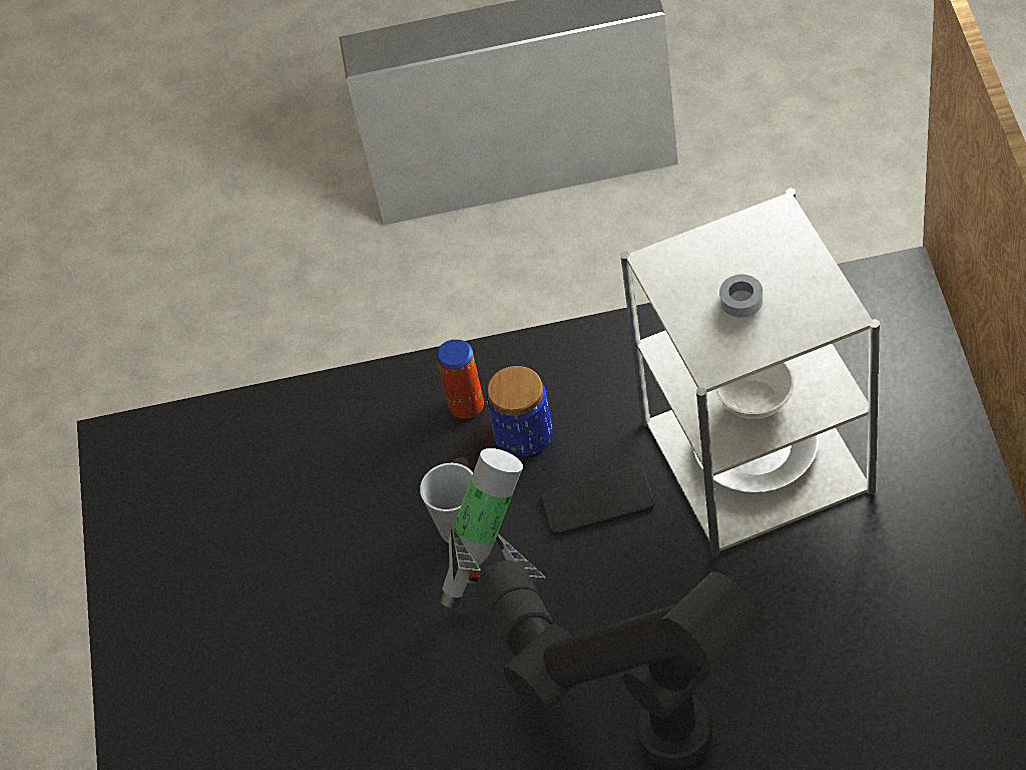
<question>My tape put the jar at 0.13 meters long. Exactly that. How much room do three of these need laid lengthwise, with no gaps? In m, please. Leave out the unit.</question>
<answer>0.39</answer>
